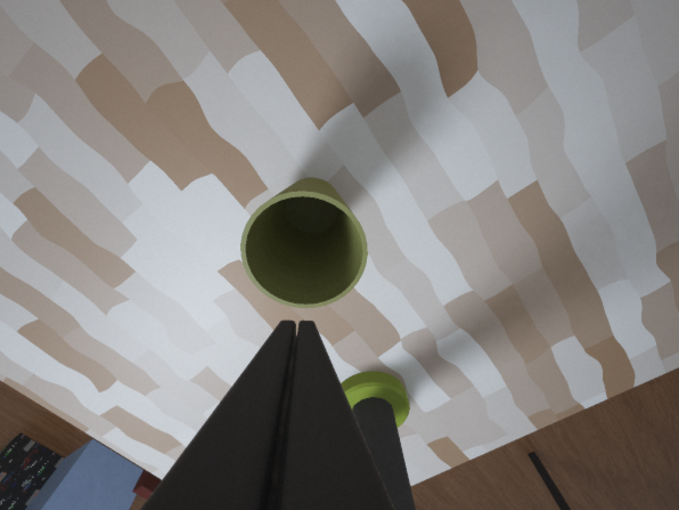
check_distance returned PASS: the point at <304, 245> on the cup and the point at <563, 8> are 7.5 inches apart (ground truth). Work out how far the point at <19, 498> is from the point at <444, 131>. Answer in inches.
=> Measured point to point, the point at <19, 498> and the point at <444, 131> are 71.6 inches apart.
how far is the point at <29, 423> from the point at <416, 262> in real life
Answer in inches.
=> Going straight from the point at <416, 262> to the point at <29, 423> covers 68.2 inches.
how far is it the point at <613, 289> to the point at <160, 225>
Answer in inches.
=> A string stretched from the point at <613, 289> to the point at <160, 225> would measure 13.3 inches.
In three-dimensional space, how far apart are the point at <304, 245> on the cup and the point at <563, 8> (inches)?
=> A straight line from the point at <304, 245> on the cup to the point at <563, 8> would be 7.5 inches long.
